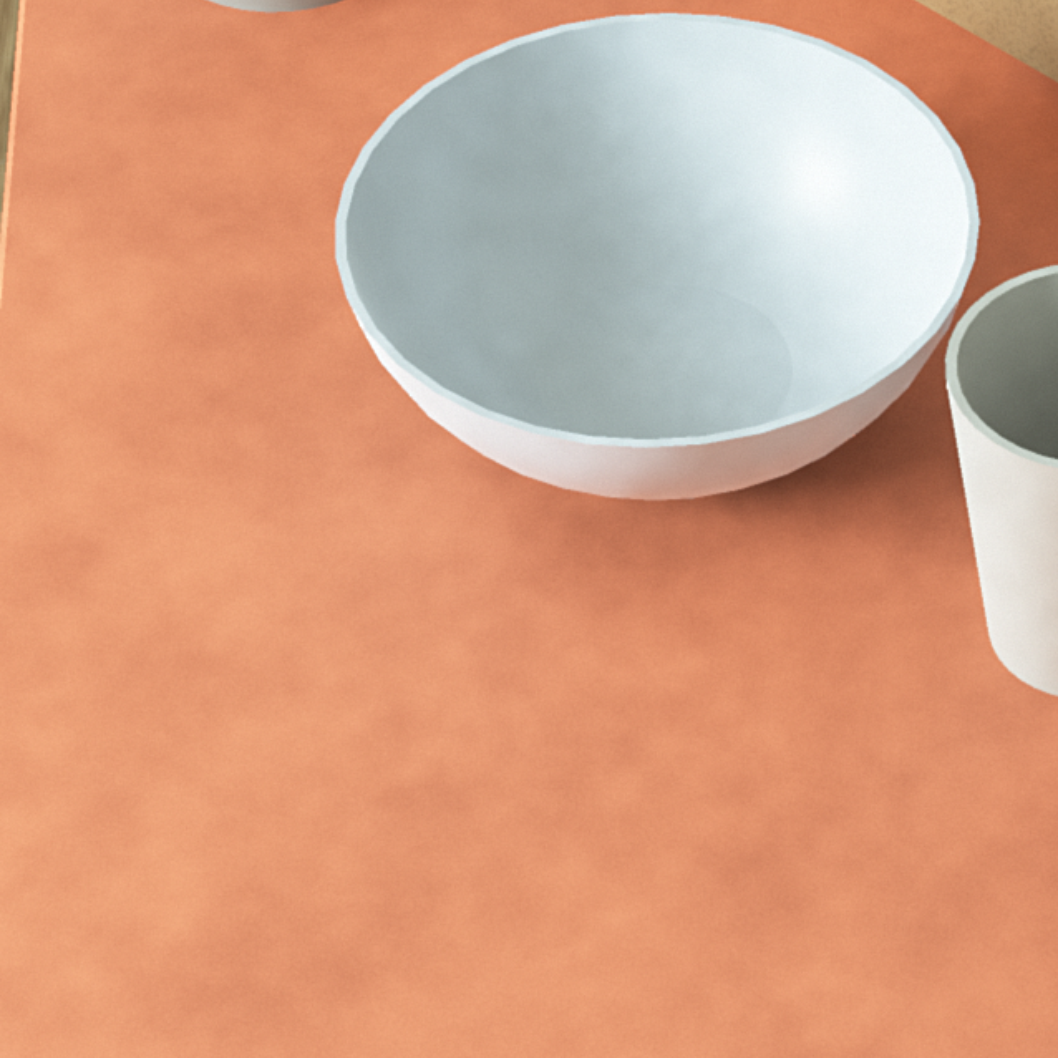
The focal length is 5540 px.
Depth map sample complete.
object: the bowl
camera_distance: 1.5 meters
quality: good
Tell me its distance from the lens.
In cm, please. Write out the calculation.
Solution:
Depth = 150.0 cm, as given
No estimate is needed, so the answer is 150.0 cm.
